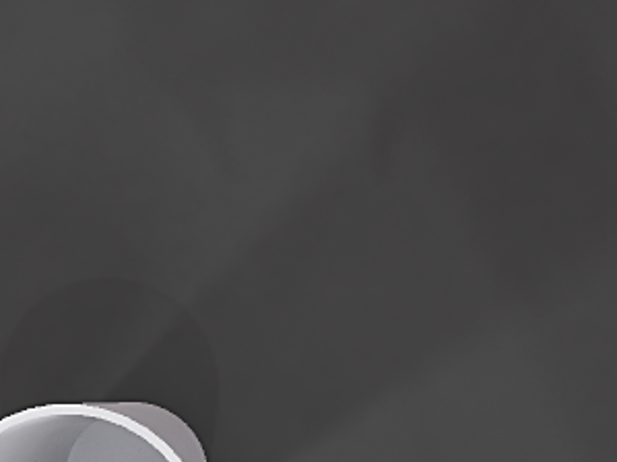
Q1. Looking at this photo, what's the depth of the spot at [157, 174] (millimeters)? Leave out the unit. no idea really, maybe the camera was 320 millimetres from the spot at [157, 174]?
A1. 412

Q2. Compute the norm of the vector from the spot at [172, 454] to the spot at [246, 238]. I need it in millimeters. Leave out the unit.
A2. 128

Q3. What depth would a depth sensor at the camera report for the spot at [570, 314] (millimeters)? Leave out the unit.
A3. 407

